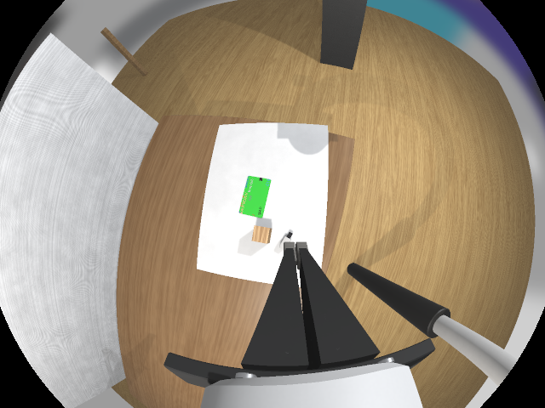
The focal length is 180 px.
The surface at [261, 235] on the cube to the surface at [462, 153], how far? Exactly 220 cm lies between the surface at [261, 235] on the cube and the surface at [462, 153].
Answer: 220 cm
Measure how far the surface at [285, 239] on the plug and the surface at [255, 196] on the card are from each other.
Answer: 11.1 cm
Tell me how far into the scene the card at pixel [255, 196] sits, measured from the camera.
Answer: 38.5 cm
